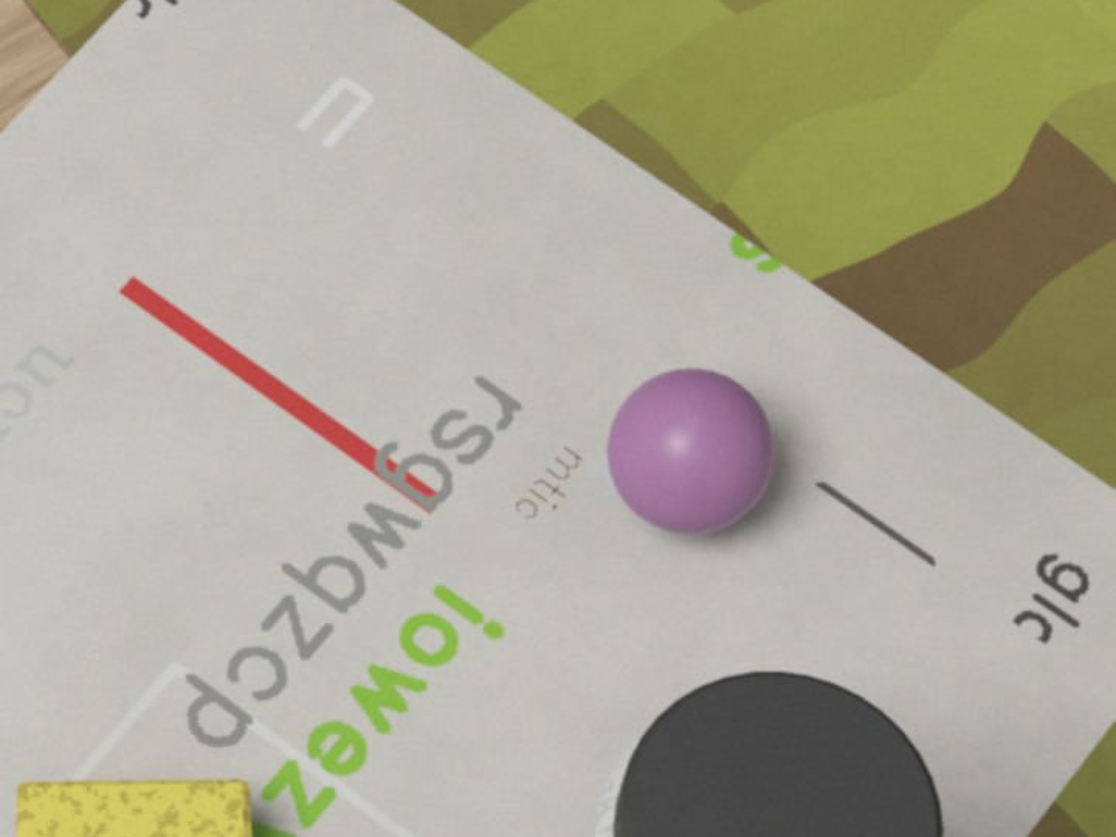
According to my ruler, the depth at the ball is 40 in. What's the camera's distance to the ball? 40 in
